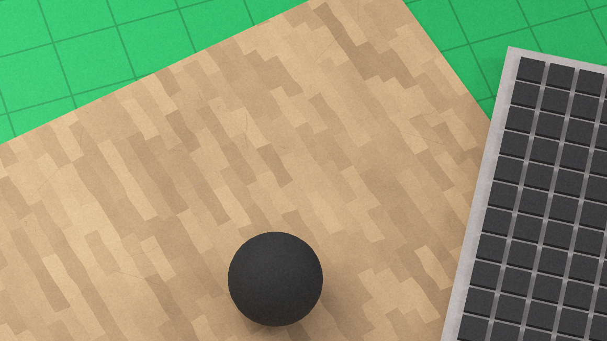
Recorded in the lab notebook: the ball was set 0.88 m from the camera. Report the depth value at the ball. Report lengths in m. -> 0.88 m.
